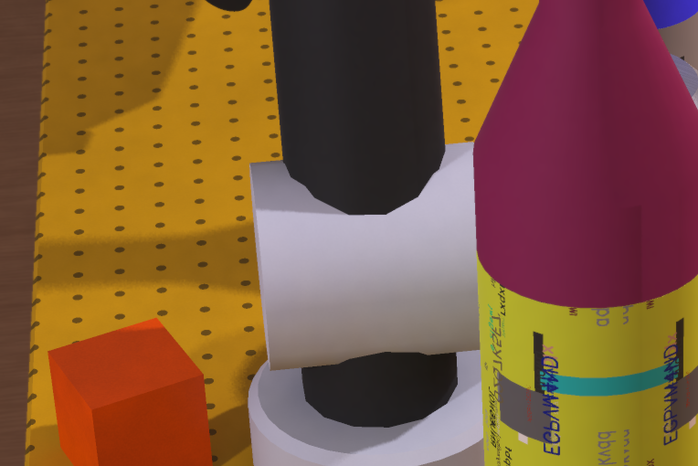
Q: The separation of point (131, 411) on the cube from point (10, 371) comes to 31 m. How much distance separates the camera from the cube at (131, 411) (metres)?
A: ~1.047 m.
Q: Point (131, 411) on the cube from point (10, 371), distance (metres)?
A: About 1.755 m, going by the photo. Is 31 m a typo?
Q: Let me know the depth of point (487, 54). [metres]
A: ~1.351 m.
